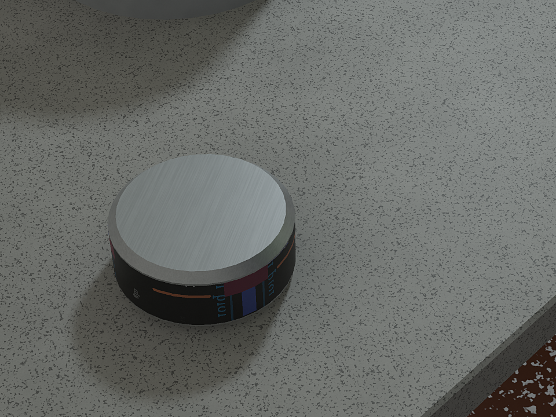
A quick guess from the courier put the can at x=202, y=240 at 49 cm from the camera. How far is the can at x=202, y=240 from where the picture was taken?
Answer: 59 cm.
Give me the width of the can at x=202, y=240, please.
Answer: 8 cm.
